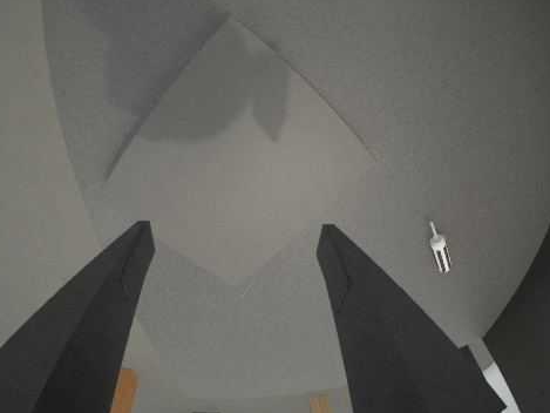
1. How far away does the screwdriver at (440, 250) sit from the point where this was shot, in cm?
27.9
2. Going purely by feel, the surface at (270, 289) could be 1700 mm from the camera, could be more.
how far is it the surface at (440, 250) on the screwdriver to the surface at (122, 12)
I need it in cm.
39.9
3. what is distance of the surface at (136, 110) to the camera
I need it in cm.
18.4
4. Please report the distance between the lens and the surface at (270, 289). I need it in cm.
29.5
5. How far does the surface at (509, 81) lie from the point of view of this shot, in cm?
20.6
